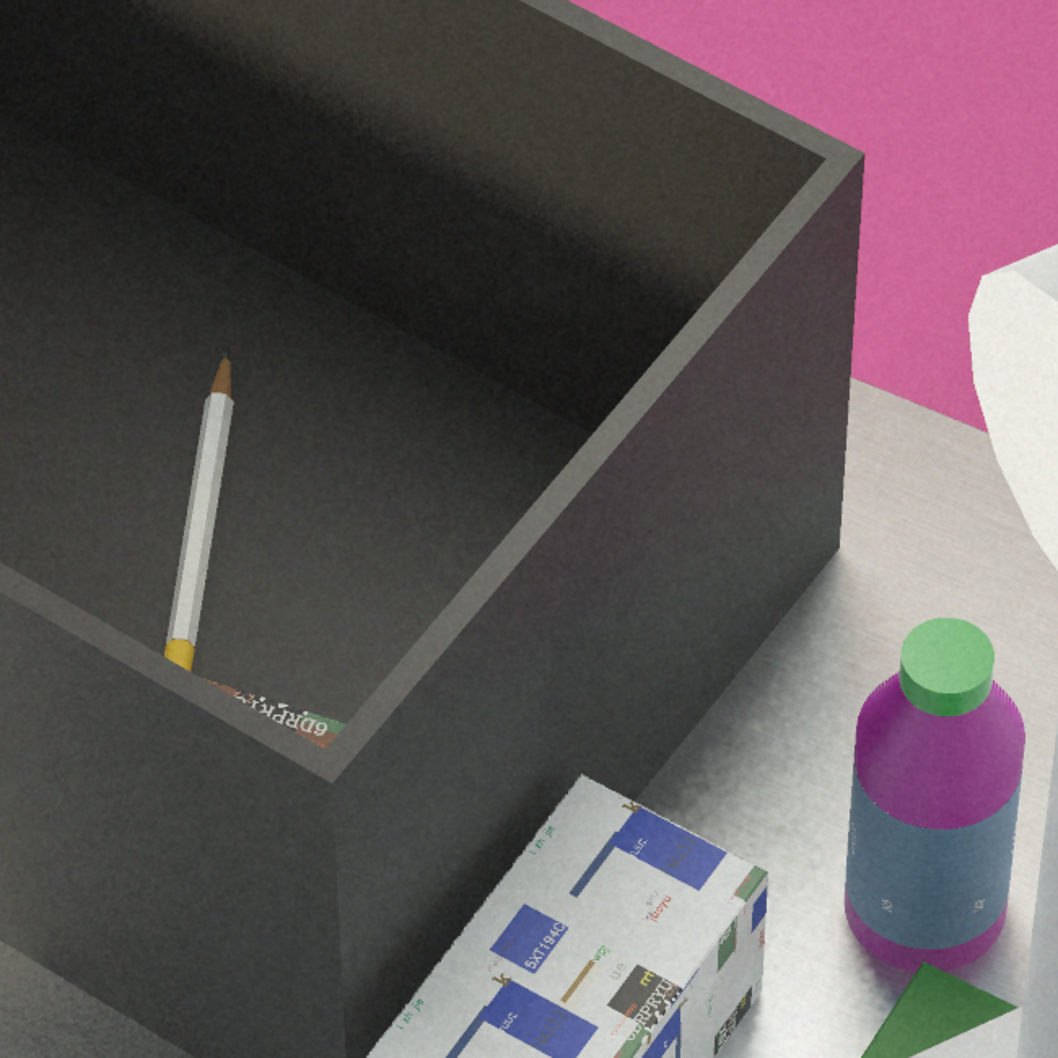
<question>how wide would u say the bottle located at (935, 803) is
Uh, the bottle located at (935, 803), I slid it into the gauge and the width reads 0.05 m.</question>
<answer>0.05 m</answer>
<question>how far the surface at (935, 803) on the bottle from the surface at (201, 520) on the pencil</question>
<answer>Approximately 0.3 m</answer>
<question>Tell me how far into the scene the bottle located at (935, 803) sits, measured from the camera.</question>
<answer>Approximately 1.89 m</answer>
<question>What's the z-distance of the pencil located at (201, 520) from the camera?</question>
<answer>Approximately 2.06 m</answer>
